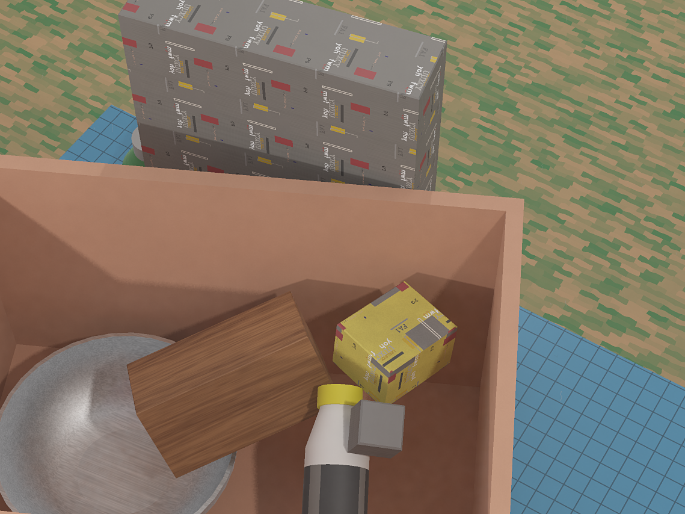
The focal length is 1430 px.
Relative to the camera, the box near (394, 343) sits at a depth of 91.9 cm.
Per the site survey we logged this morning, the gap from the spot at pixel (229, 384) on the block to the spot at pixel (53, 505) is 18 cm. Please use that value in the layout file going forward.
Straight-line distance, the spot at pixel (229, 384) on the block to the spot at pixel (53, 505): 18 cm.
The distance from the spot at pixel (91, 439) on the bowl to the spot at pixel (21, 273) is 13.6 cm.
